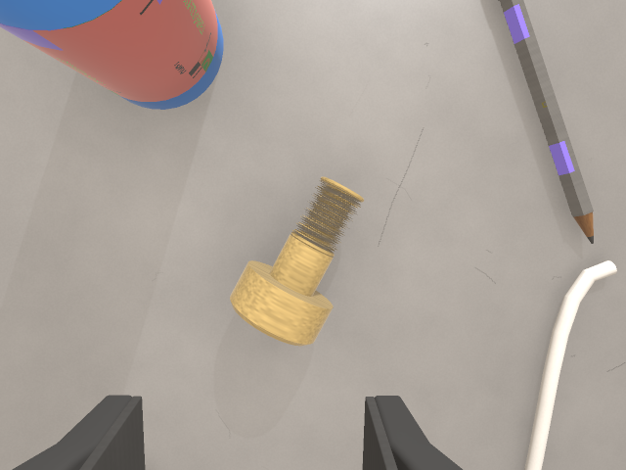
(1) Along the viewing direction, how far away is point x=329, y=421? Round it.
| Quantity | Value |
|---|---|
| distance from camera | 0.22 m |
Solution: 0.22 m
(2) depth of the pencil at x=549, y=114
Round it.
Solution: 0.2 m
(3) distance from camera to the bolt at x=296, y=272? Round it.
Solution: 0.18 m
